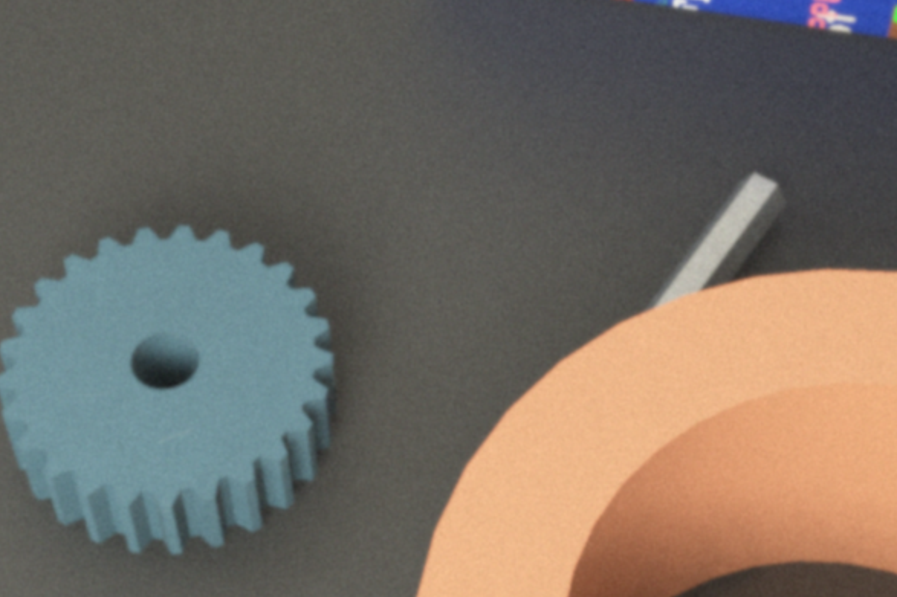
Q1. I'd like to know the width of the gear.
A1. 4.7 centimeters

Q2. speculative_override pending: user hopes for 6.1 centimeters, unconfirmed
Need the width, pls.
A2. 4.7 centimeters

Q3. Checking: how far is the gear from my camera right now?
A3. 33 centimeters

